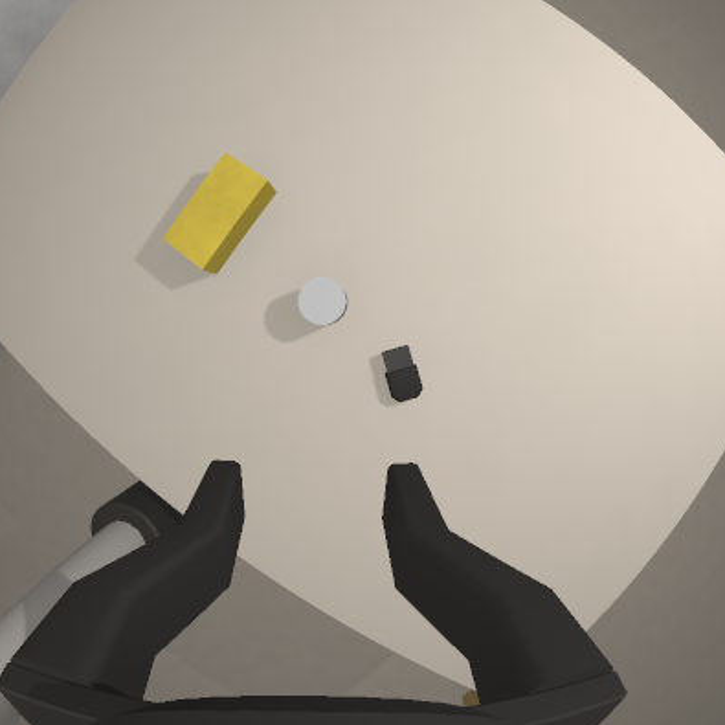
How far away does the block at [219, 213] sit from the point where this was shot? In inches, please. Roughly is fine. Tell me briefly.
Along the camera's viewing axis, the block at [219, 213] is 14 inches out.

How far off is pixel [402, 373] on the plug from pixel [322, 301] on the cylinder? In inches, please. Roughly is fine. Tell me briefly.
Between pixel [322, 301] on the cylinder and pixel [402, 373] on the plug, the distance is 4 inches.

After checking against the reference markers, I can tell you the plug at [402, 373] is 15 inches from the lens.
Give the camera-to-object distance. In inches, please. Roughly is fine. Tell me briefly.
Seen from the camera, the plug at [402, 373] lies at a depth of 15 inches.

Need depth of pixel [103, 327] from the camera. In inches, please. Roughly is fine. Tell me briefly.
The camera sees pixel [103, 327] at a depth of 16 inches.

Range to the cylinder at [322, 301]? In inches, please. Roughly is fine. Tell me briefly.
Along the camera's viewing axis, the cylinder at [322, 301] is 14 inches out.

